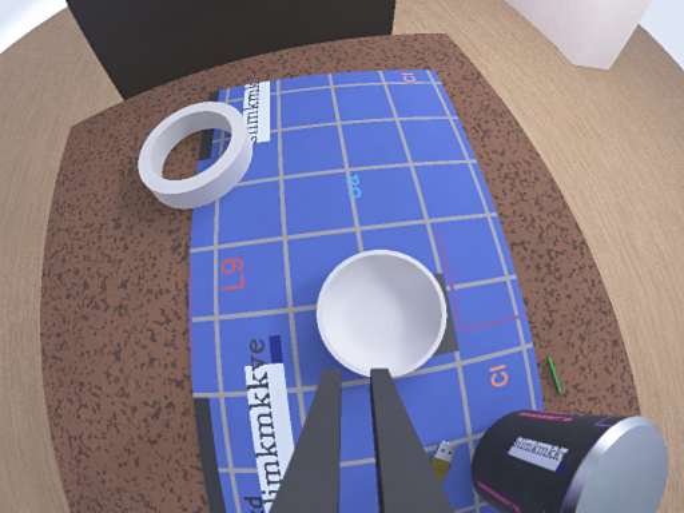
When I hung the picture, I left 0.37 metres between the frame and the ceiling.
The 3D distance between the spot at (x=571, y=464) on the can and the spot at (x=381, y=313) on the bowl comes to 0.15 metres.
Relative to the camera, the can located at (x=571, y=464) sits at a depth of 0.09 metres.
